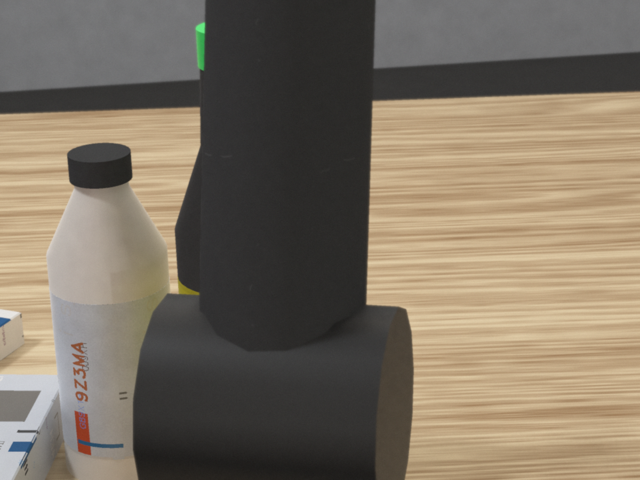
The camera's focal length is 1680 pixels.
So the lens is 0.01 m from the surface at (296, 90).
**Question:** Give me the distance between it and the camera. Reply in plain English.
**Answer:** 0.01 m can't be right. It looks like about 0.466 m.

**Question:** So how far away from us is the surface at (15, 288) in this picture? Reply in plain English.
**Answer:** Roughly 1.073 m from the viewpoint.

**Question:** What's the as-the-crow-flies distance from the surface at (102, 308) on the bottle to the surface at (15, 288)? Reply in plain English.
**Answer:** That's roughly 0.293 m.

